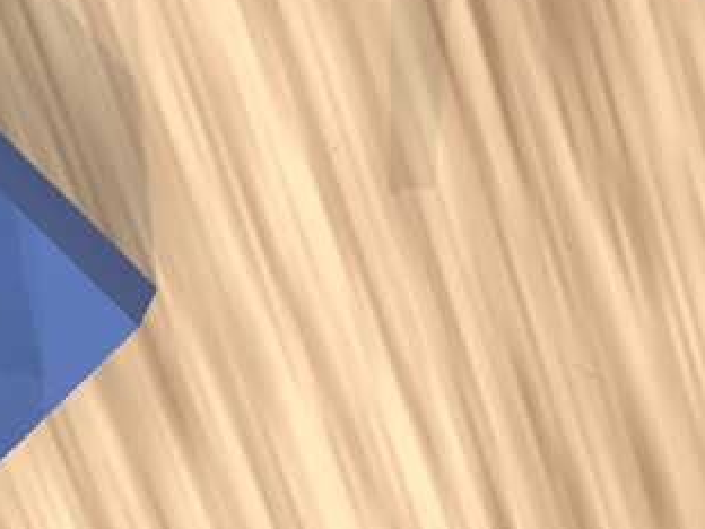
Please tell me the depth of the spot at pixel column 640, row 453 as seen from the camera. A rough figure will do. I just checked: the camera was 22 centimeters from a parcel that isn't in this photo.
19 centimeters
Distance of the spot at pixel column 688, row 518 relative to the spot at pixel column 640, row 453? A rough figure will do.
2 centimeters
